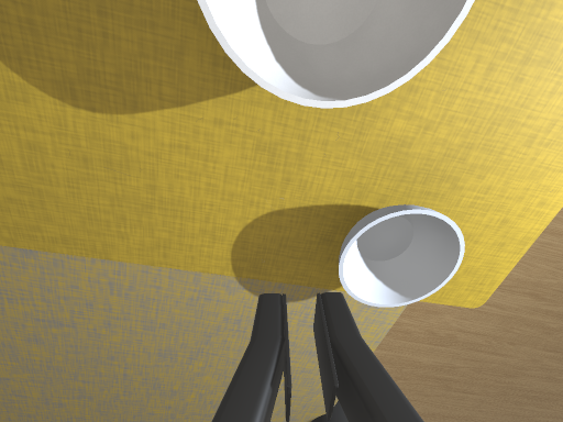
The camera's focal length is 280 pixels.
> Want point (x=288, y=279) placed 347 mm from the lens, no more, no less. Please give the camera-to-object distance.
235 mm.
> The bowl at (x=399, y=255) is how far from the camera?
221 mm.
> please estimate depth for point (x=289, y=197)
196 mm.
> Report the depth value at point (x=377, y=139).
178 mm.
